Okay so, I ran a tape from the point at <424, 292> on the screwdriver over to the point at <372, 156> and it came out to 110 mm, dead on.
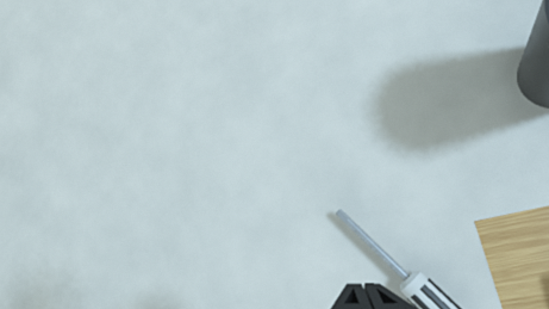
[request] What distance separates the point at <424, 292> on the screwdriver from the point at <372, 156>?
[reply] 110 mm
